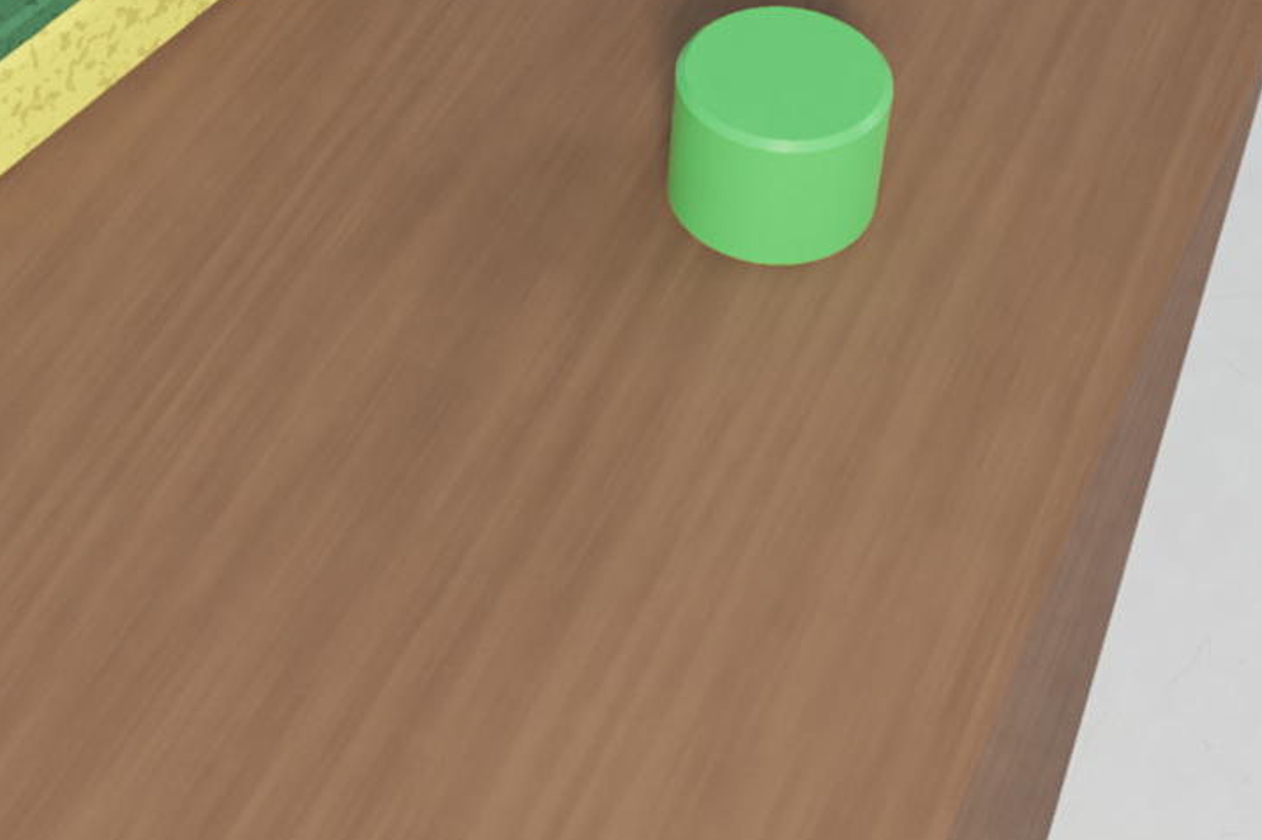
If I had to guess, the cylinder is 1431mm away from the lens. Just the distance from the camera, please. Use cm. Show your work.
Real span ≈ 3.1 cm
Edges: (674, 124), (882, 147)
Span in pixels = sqrt((882 - 674)^2 + (147 - 124)^2) = 209 px
Focal length ≈ 2720 px
Distance = focal length * real span / span in pixels = 2720 * 3.1 / 209 = 40.3 cm
